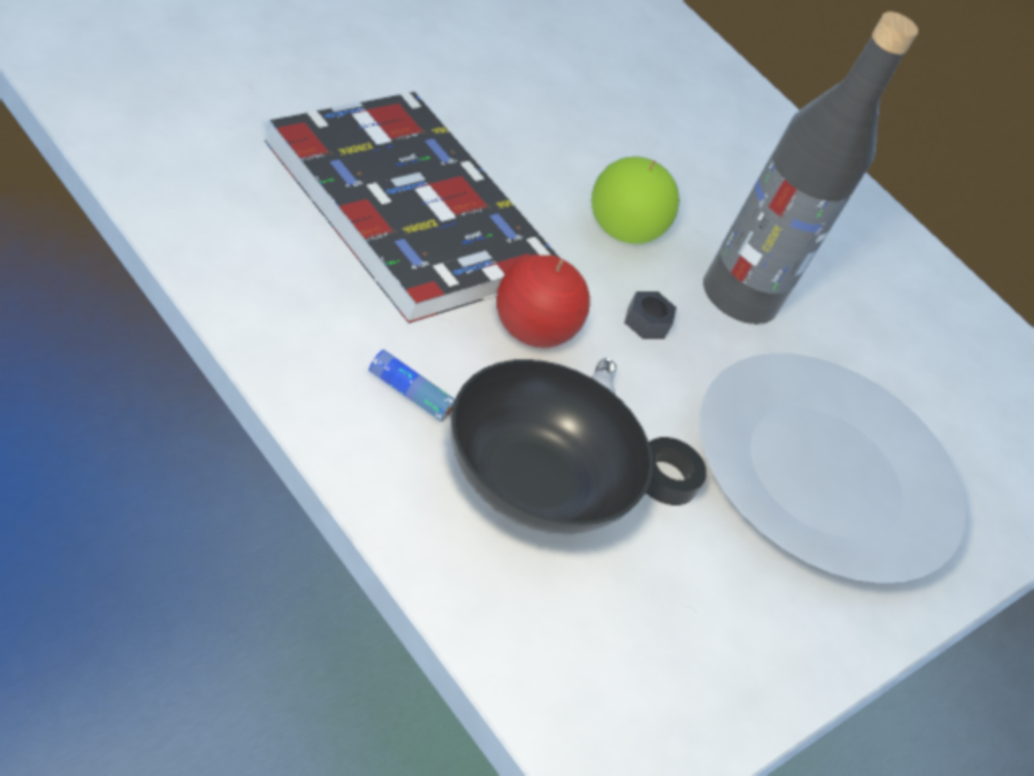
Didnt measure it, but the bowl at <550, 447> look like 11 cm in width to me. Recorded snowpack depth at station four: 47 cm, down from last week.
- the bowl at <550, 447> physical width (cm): 15
